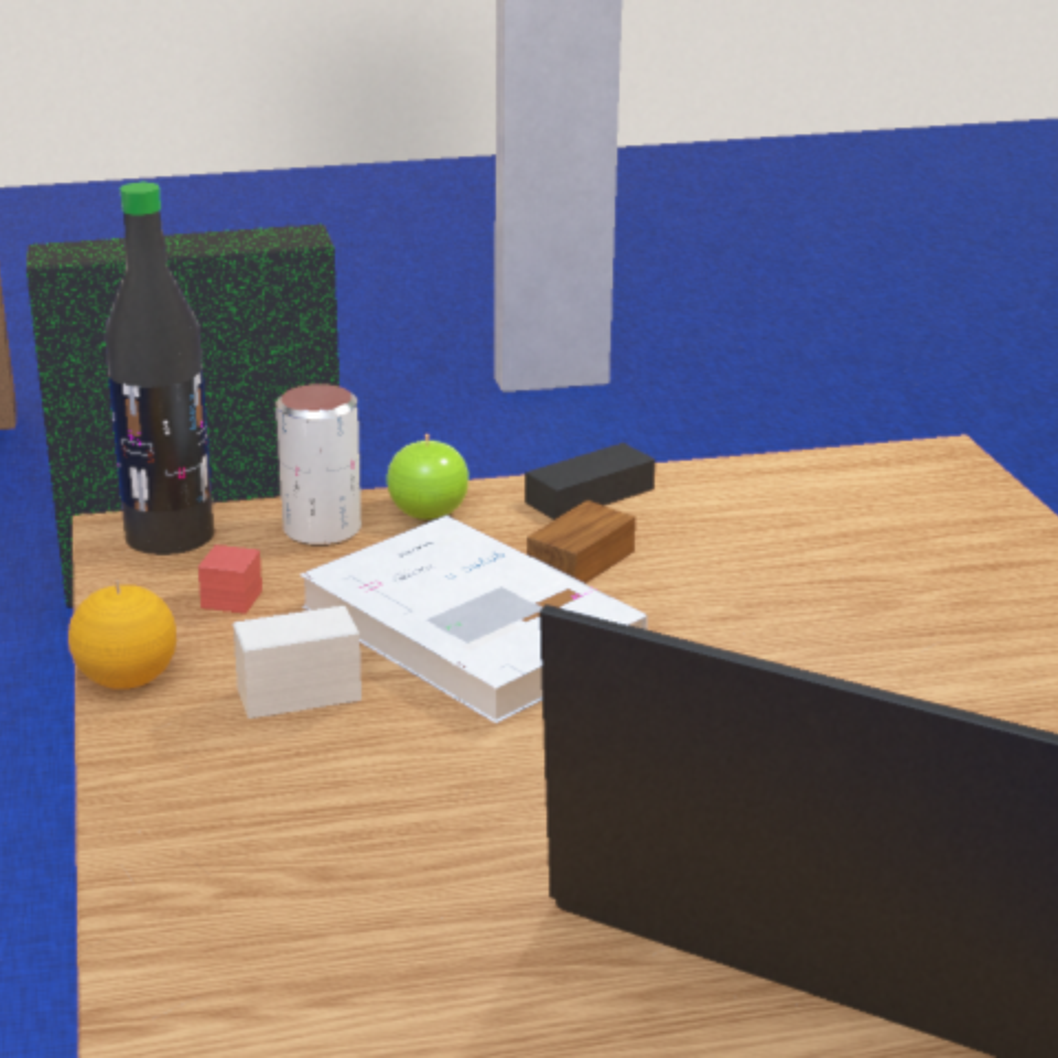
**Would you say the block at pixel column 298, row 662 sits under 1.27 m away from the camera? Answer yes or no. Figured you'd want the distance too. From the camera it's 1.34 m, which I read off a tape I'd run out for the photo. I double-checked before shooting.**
No.

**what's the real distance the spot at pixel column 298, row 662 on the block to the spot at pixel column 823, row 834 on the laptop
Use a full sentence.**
As the crow flies, the spot at pixel column 298, row 662 on the block to the spot at pixel column 823, row 834 on the laptop is 0.47 m.

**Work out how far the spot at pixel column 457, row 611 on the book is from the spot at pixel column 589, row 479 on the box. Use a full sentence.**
The vector from the spot at pixel column 457, row 611 on the book to the spot at pixel column 589, row 479 on the box has a length of 0.27 m.

